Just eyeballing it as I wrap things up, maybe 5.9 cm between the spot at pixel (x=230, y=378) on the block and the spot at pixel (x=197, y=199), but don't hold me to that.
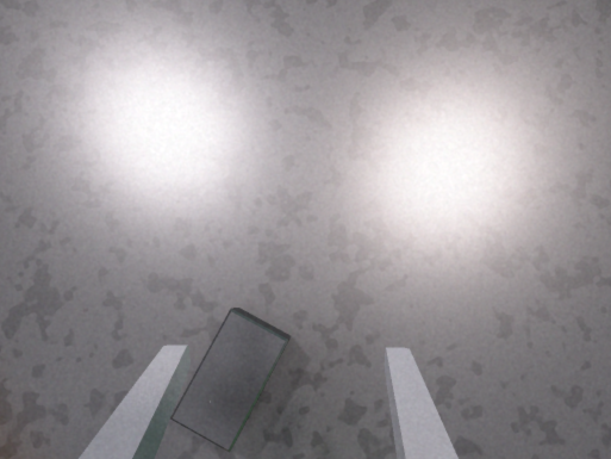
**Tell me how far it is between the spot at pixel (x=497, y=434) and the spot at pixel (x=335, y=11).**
19.5 cm

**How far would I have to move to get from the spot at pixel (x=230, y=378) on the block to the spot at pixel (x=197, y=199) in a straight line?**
7.6 cm

